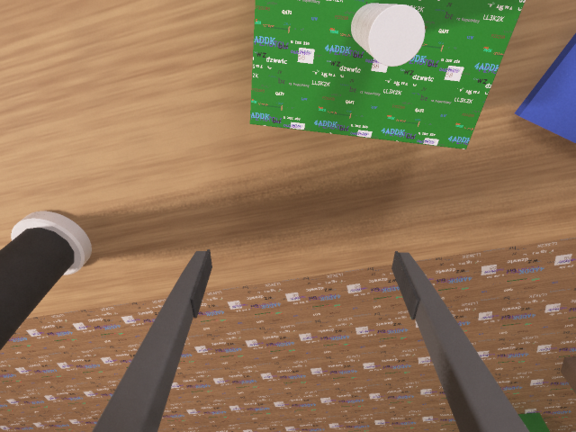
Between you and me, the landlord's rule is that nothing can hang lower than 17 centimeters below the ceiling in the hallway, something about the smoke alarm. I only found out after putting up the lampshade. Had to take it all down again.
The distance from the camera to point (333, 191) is 39 centimeters.
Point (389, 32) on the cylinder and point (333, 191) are 24 centimeters apart.
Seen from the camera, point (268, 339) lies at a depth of 163 centimeters.
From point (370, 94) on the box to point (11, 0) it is 33 centimeters.
